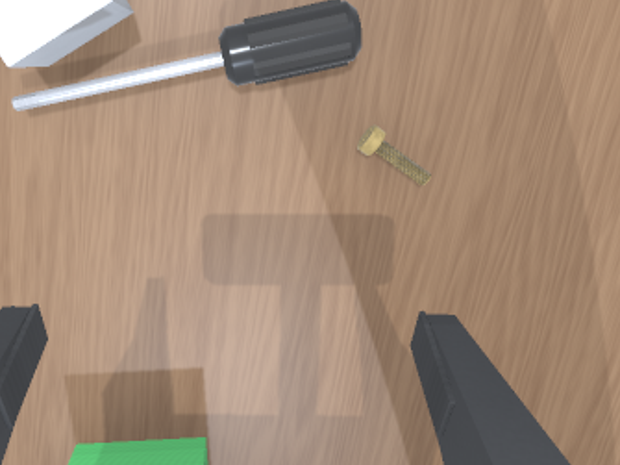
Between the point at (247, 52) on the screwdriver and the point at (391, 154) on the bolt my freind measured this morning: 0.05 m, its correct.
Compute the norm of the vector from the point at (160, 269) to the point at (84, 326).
0.03 m.
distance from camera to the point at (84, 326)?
0.17 m.
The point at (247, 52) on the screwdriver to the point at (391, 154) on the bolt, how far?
0.05 m.
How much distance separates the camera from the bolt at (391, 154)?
0.16 m.
